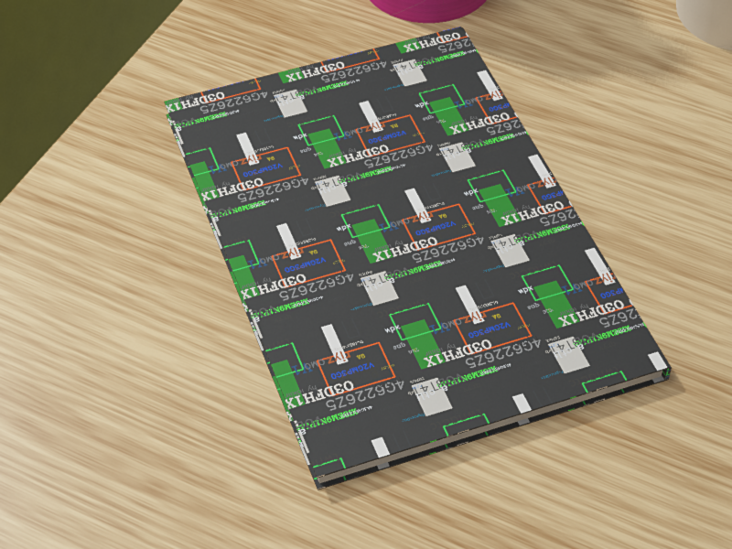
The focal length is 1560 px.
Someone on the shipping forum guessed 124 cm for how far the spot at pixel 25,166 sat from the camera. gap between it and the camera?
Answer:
122.6 cm
